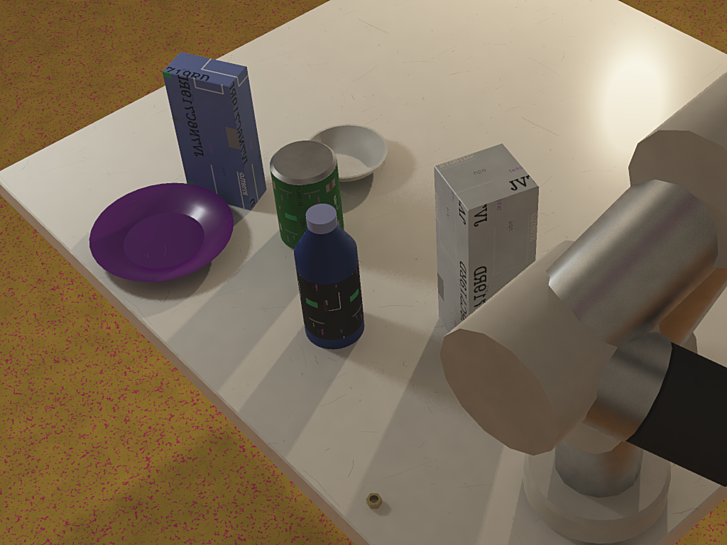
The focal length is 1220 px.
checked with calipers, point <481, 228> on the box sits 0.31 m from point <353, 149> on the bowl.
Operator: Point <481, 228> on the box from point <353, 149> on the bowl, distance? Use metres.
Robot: 0.31 m
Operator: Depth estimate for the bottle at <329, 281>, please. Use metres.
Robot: 0.906 m
